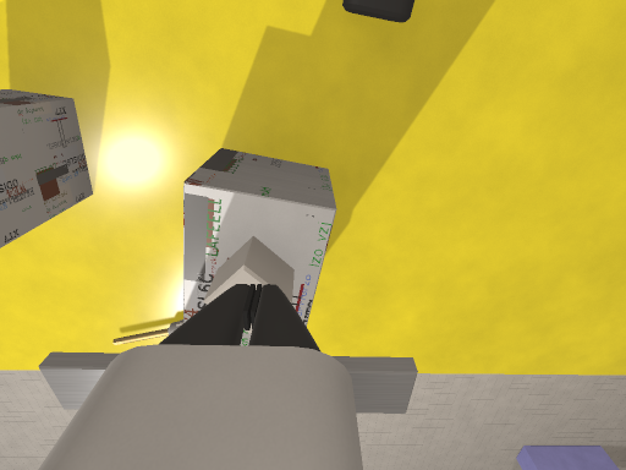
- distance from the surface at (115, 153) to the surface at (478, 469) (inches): 90.1
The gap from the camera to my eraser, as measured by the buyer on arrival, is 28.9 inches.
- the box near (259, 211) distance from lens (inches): 6.6
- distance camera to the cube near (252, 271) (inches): 5.9
